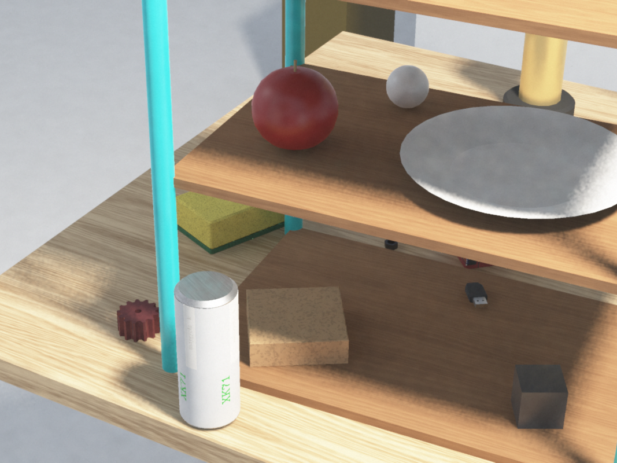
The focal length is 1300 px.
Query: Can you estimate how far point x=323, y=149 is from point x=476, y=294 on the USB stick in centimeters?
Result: 24.4 centimetres
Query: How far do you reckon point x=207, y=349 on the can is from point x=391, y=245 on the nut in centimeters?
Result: 35.5 centimetres
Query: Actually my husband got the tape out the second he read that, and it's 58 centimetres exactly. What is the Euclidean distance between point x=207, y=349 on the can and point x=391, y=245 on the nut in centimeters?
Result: 58 centimetres
